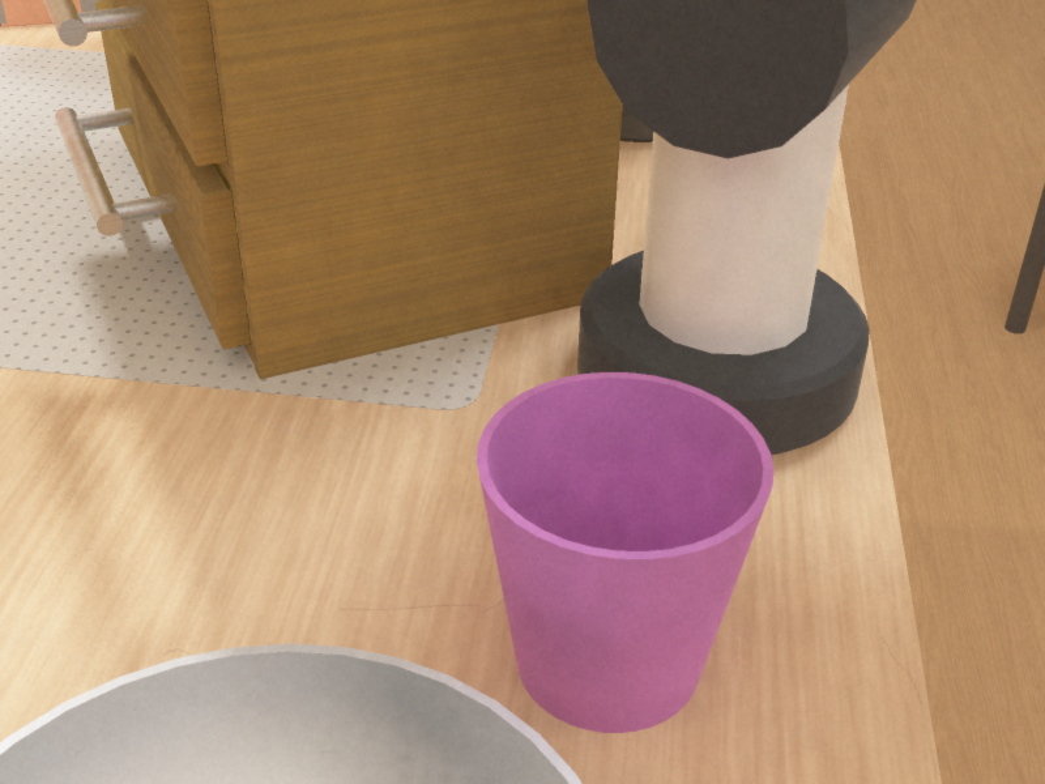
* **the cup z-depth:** 42.3 centimetres
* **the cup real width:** 7.6 centimetres
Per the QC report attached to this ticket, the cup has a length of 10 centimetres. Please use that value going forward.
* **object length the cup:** 10 centimetres
